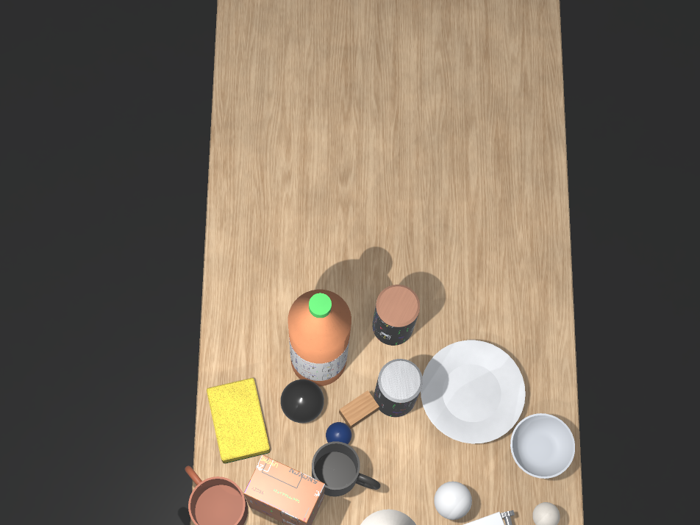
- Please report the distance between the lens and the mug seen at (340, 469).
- Around 1.76 m
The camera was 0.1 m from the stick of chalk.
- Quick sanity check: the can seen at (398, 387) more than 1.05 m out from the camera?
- Yes
